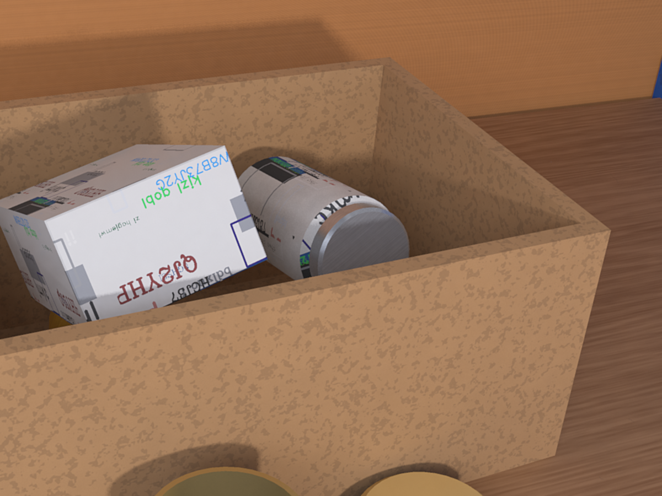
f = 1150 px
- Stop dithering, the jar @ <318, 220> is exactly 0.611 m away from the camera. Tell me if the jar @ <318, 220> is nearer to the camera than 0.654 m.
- Yep
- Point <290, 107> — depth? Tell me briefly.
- 0.724 m from the camera.
